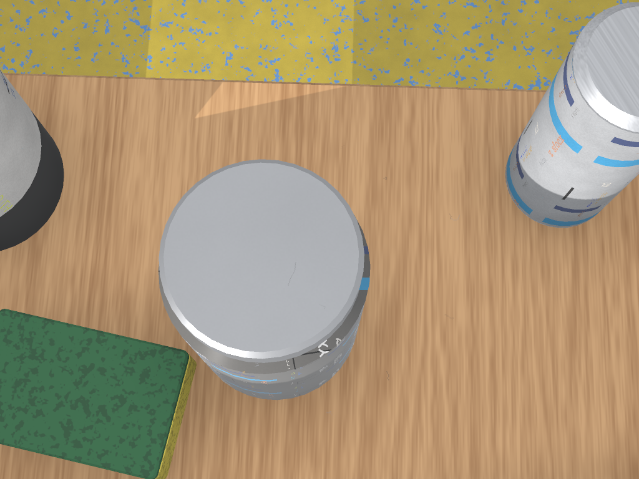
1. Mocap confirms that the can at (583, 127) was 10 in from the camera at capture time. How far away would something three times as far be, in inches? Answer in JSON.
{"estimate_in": 30}
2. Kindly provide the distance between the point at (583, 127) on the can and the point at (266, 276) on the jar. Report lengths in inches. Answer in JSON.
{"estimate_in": 3.9}
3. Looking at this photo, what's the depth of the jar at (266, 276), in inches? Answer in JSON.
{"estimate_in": 9.1}
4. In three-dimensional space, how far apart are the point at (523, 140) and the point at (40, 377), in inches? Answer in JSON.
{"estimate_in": 6.9}
